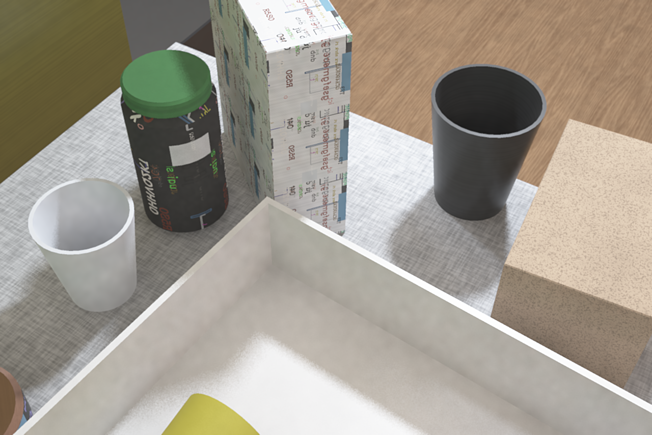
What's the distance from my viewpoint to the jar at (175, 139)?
around 23.9 inches
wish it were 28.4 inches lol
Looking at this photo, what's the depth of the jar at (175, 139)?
around 23.9 inches
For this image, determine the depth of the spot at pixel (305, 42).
around 21.2 inches
